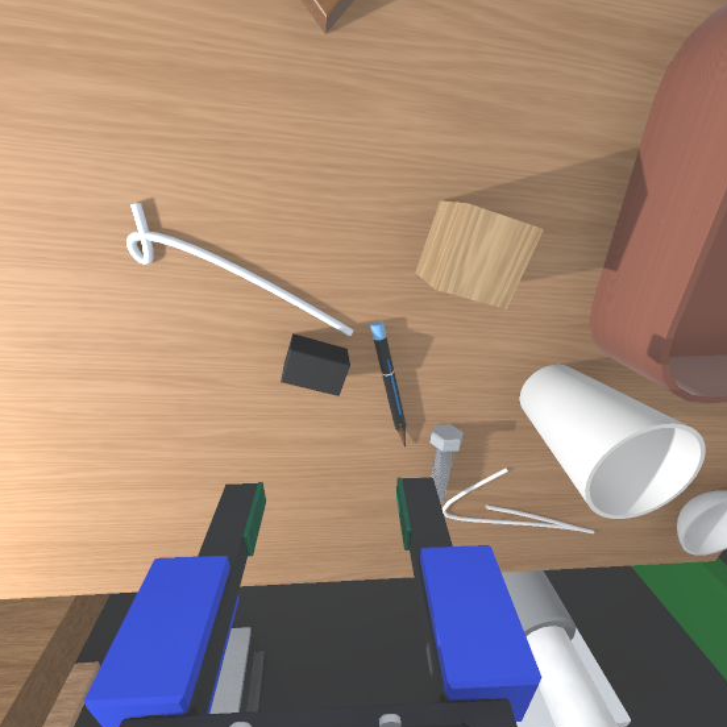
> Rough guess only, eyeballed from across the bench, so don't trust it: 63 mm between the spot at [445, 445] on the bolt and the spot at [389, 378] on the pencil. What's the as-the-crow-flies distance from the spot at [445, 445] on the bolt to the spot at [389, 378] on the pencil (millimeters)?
77 mm
